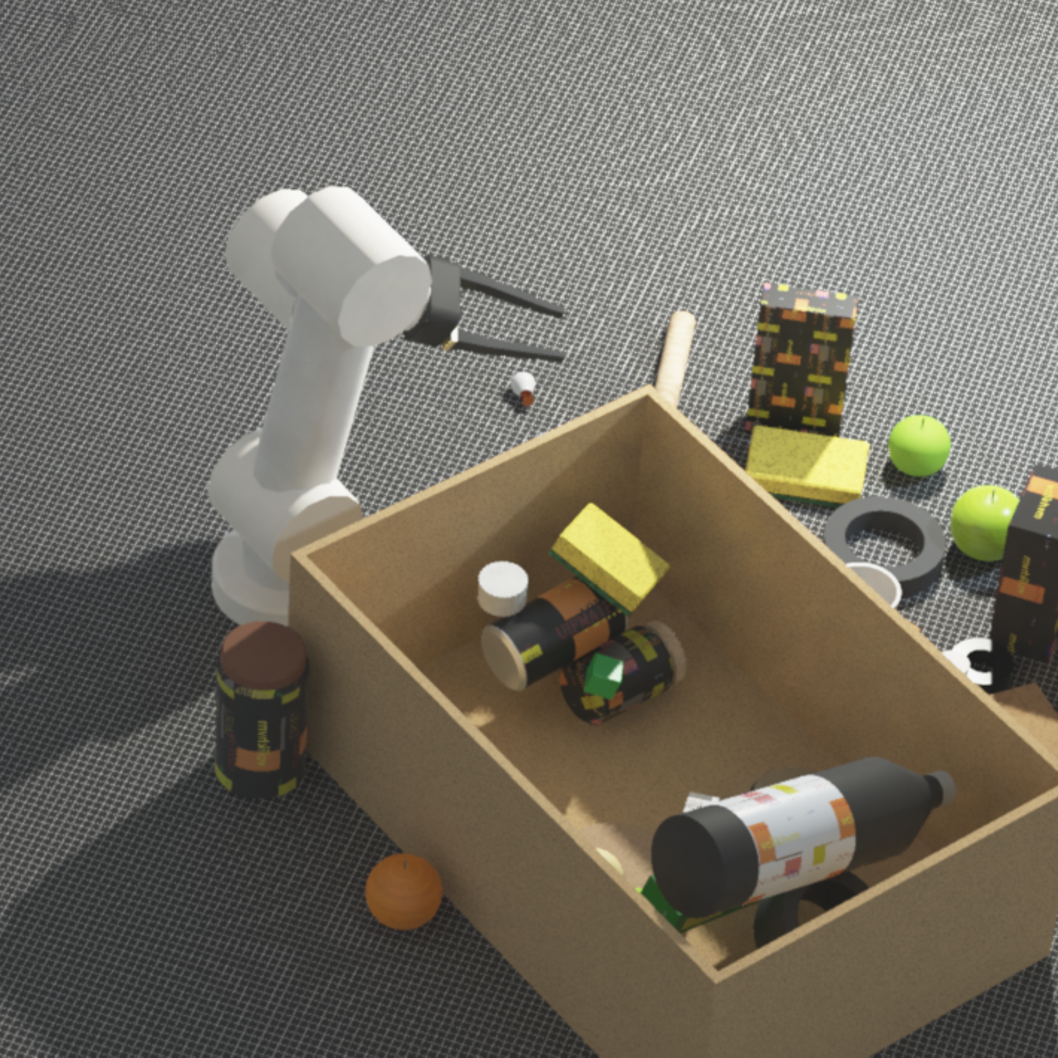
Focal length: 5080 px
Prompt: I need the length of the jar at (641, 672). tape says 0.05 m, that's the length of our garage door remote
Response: 0.12 m

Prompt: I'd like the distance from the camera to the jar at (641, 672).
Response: 4.6 m

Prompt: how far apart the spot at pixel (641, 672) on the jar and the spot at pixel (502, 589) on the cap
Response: 0.16 m

